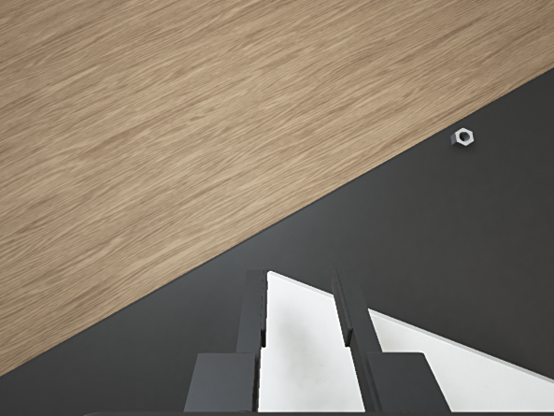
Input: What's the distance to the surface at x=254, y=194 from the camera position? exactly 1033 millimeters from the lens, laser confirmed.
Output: 1033 millimeters.
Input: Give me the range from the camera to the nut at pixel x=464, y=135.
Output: ~226 millimeters.
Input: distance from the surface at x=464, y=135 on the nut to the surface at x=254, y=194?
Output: ~839 millimeters.
